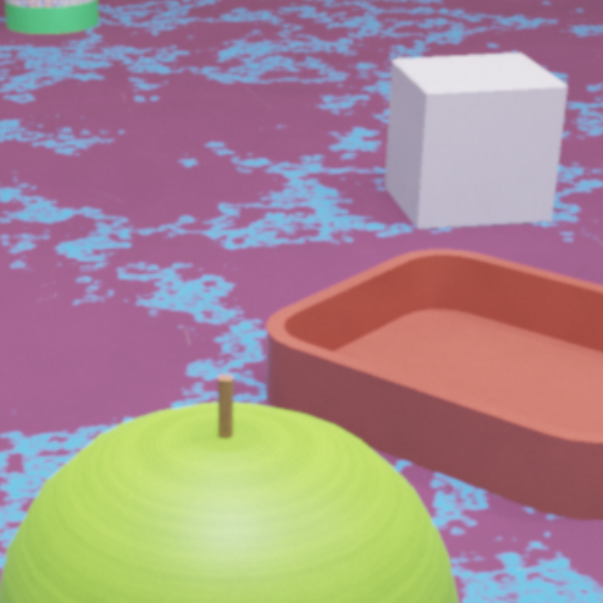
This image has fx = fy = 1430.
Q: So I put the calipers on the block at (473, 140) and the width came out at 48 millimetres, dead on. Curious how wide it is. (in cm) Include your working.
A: Real span = 4.8 cm (your figure)
No estimate is needed, so the answer is 4.8 cm.
